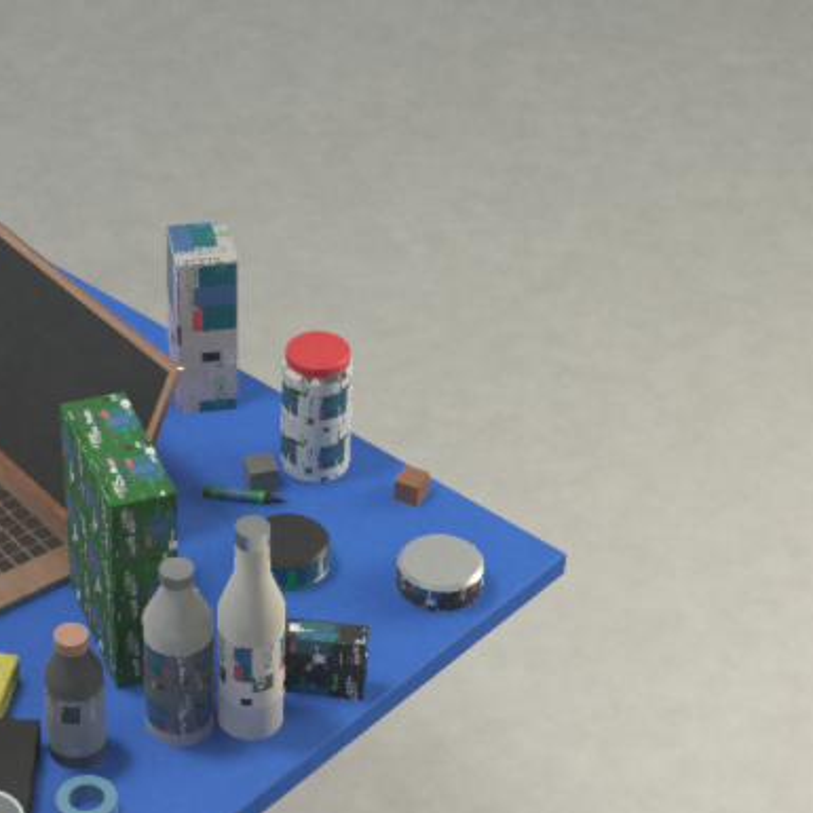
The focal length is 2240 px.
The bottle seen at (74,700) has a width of 0.05 metres.
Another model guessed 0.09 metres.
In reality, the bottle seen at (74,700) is 0.05 metres wide.
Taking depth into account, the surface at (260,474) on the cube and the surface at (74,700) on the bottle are 0.43 metres apart.
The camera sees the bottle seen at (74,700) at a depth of 1.96 metres.
